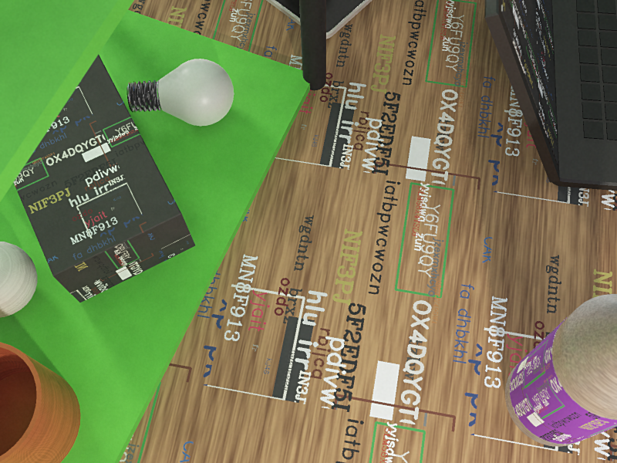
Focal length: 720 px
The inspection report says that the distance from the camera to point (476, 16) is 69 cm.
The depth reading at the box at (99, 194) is 54 cm.
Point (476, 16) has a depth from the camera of 69 cm.
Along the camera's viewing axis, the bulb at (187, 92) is 59 cm out.
